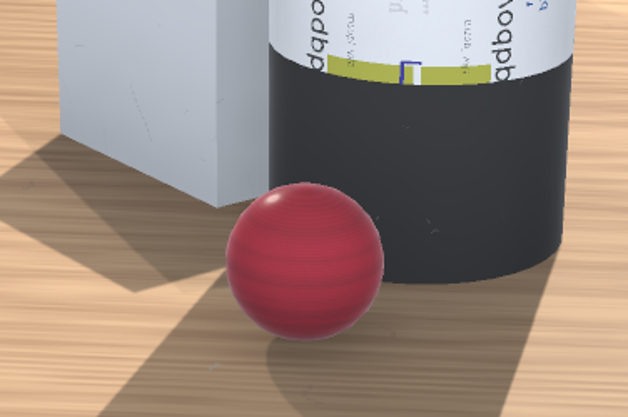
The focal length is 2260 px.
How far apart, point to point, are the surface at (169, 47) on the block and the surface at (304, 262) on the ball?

9.6 centimeters

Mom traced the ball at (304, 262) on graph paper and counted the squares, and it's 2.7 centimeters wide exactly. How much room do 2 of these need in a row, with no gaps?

5.4 centimeters

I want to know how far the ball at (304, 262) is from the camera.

38.3 centimeters

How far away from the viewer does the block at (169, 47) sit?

45.9 centimeters

